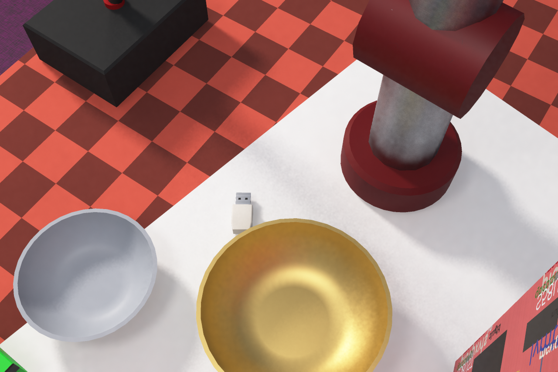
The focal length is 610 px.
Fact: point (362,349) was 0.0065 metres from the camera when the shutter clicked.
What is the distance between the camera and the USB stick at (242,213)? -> about 0.469 metres
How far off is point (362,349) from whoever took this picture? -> About 0.411 metres, going by the photo. Is 0.0065 metres a typo?
